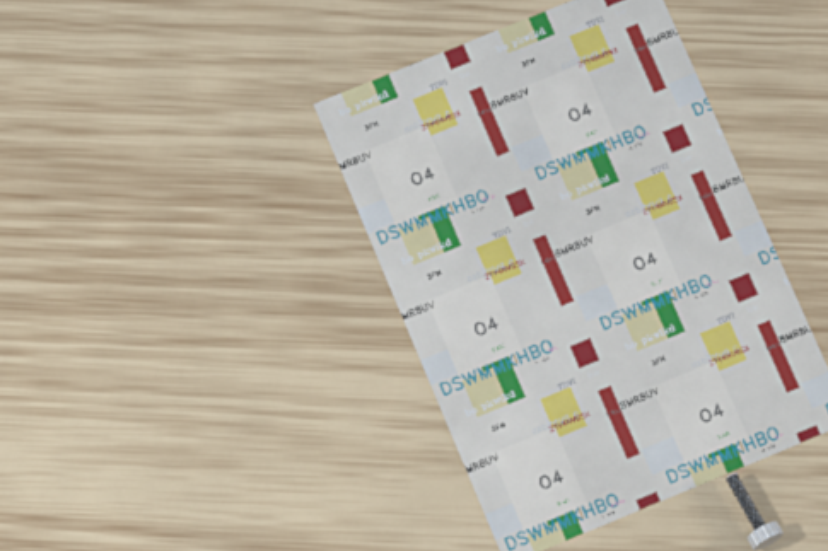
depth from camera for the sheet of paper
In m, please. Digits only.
2.29

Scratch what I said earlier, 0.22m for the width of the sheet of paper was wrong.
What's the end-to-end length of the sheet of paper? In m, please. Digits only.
0.3

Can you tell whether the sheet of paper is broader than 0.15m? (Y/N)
Y

